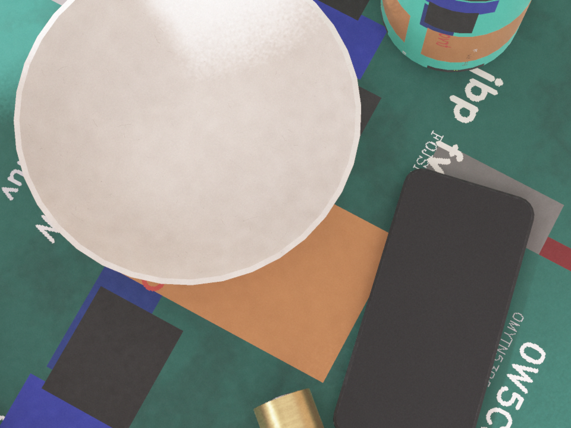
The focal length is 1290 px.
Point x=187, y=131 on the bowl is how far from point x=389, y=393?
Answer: Approximately 0.19m.
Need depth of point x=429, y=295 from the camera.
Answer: Approximately 0.73m.
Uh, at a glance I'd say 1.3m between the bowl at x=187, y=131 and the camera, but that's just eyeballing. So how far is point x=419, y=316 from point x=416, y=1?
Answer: Approximately 0.18m.
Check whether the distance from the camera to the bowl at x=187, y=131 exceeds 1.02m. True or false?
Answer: False.
